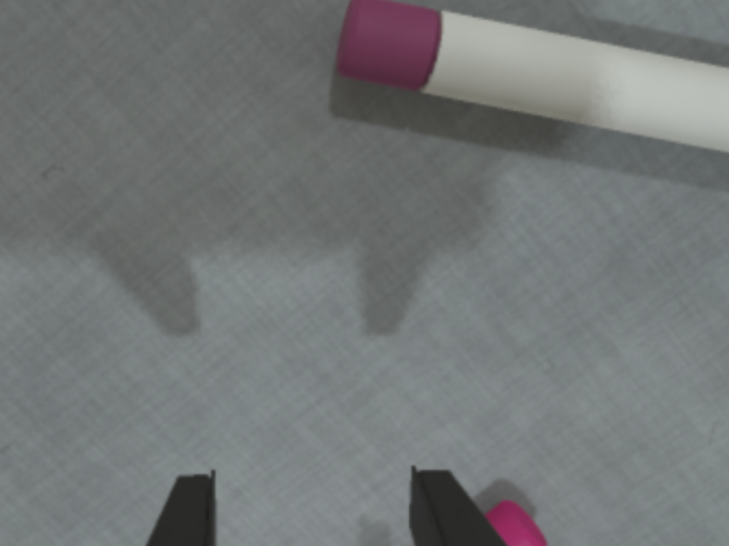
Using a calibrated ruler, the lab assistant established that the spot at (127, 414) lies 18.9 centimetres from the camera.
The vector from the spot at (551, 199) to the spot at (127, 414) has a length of 10.2 centimetres.
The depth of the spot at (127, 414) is 18.9 centimetres.
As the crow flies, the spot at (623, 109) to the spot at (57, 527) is 15.1 centimetres.
